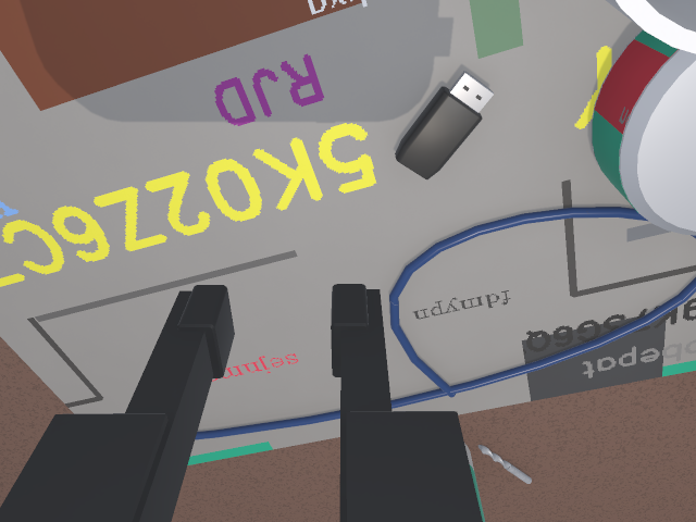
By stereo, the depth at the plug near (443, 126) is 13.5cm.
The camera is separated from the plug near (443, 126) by 13.5cm.
